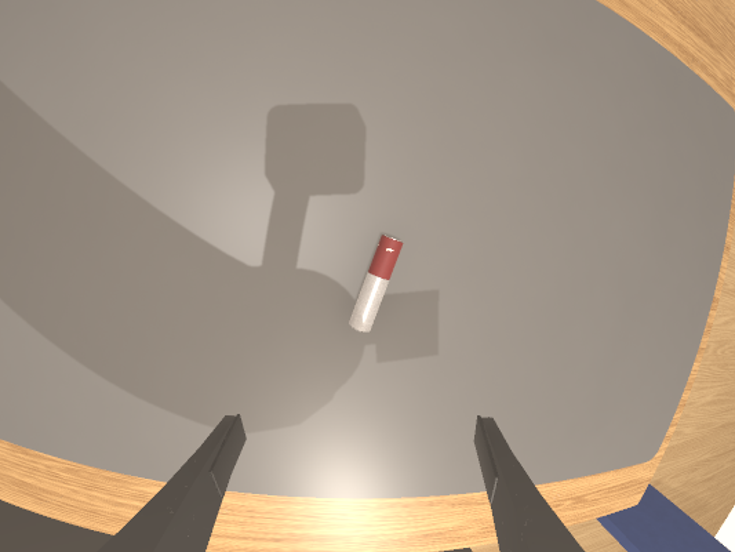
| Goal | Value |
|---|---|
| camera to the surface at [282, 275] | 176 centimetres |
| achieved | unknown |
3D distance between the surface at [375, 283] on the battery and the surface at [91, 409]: 17 centimetres
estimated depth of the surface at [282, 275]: 18 centimetres
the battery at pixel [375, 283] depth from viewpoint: 17 centimetres
